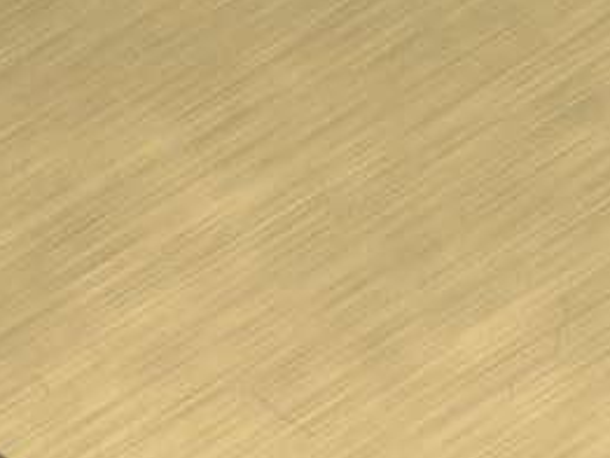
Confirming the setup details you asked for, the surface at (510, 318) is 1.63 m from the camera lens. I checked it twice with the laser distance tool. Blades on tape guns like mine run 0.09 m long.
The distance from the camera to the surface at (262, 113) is 1.65 m.
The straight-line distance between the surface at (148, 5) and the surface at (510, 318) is 0.15 m.
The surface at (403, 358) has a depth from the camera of 1.62 m.
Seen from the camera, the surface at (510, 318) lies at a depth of 1.63 m.
